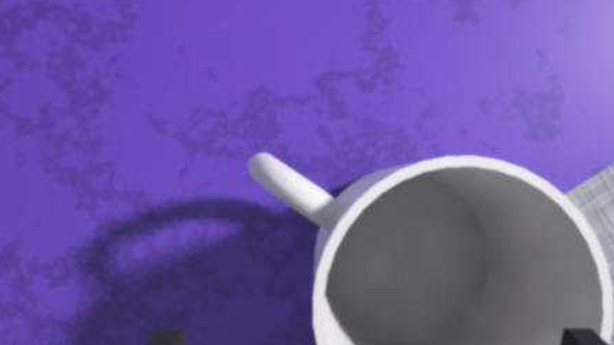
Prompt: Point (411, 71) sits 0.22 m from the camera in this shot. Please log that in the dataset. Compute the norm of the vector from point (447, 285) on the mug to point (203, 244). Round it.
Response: roughly 0.1 m

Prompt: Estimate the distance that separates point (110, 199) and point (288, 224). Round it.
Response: roughly 0.07 m

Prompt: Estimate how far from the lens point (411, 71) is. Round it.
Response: 0.22 m

